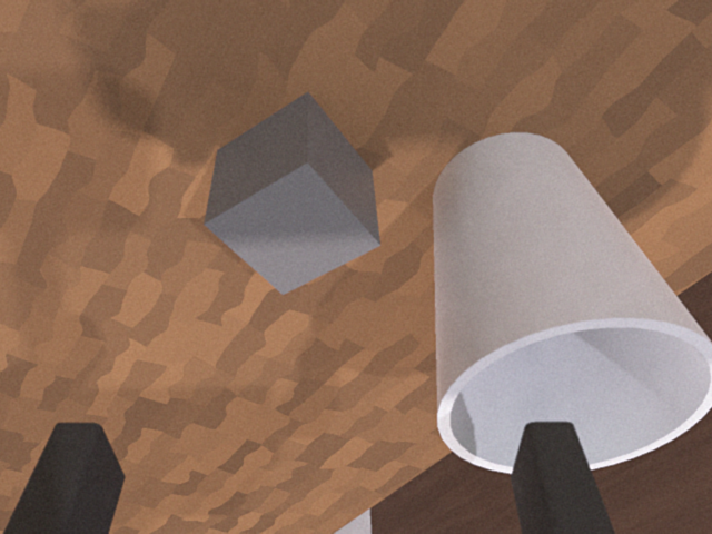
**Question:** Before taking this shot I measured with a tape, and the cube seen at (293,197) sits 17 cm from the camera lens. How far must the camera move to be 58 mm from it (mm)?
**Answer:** That comes to 112 mm.

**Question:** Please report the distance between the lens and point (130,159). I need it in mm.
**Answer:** Along the camera's viewing axis, point (130,159) is 201 mm out.

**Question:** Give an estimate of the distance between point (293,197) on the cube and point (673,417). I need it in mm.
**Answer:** Point (293,197) on the cube and point (673,417) are 114 mm apart.

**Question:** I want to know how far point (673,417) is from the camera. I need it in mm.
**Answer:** The distance from the camera to point (673,417) is 169 mm.

